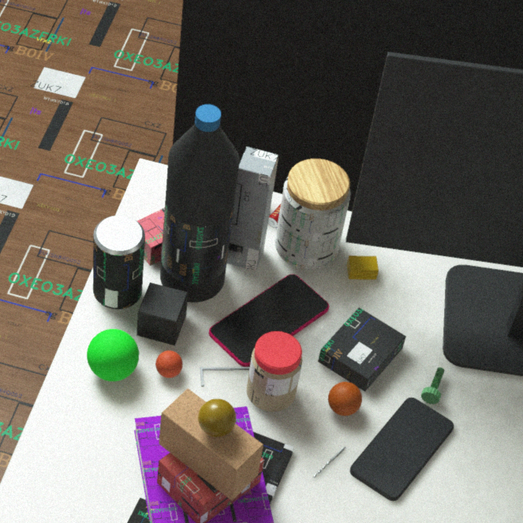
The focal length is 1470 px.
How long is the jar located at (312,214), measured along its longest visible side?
~15 centimetres
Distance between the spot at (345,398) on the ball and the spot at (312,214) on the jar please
~25 centimetres
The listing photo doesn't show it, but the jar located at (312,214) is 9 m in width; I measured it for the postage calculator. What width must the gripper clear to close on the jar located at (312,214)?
Roughly 9 centimetres. The 9 m figure must have the wrong number or unit.
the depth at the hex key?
~189 centimetres
